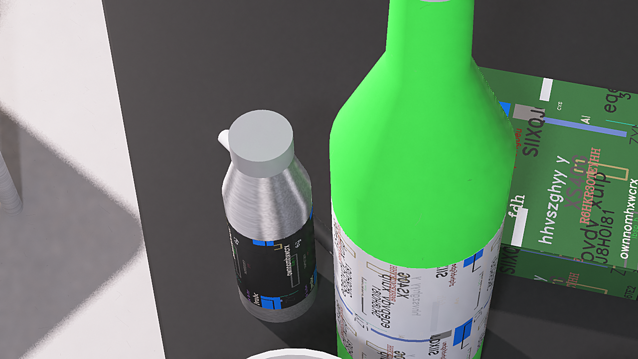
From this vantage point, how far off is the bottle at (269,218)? Approx. 56.8 cm.
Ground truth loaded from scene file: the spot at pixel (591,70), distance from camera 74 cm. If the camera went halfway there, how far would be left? 37 cm.
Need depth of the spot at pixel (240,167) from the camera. Approx. 54.5 cm.
